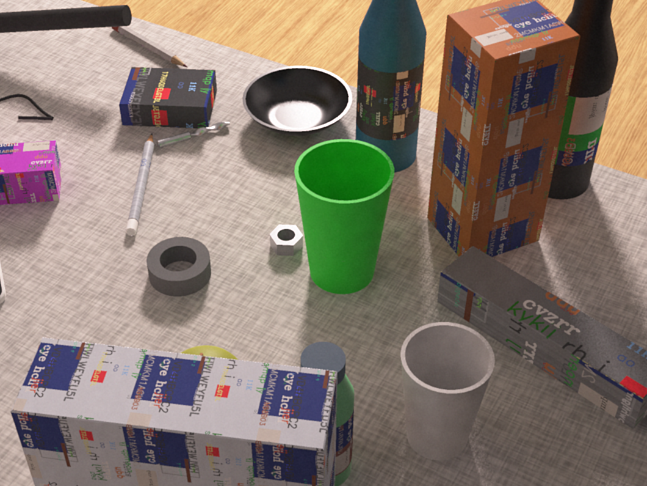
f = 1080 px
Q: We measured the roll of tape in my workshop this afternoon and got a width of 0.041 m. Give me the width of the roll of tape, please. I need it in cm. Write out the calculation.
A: Real span ≈ 4.1 cm (your figure)
No estimate is needed, so the answer is 4.1 cm.
